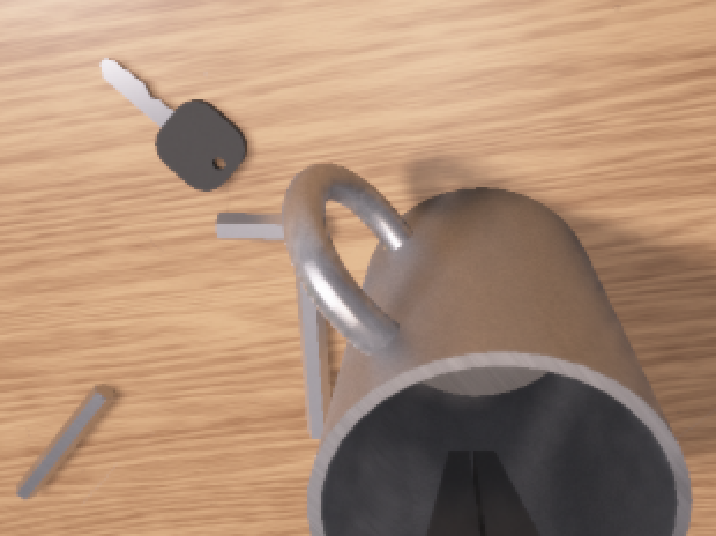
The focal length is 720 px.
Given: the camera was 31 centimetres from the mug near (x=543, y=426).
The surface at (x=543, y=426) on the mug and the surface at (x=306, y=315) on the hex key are 12.1 centimetres apart.
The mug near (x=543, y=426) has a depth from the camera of 31 centimetres.
